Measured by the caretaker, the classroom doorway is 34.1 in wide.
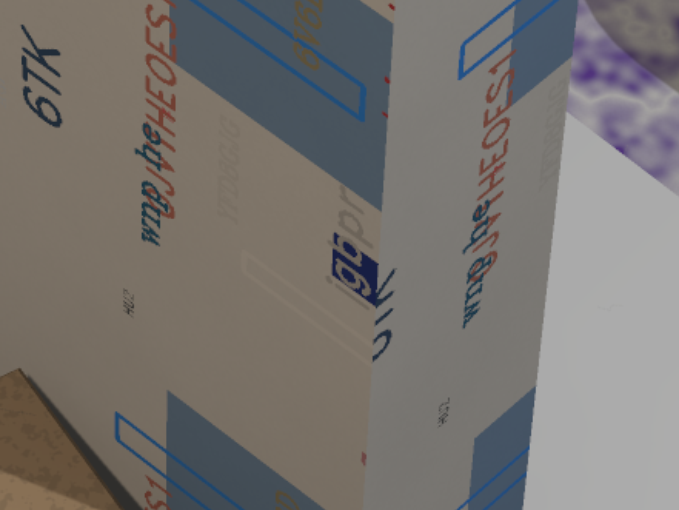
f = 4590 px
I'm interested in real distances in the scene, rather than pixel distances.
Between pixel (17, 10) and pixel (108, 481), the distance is 3.8 in.
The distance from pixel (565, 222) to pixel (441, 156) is 5.9 in.
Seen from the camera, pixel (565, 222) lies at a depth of 29.8 in.
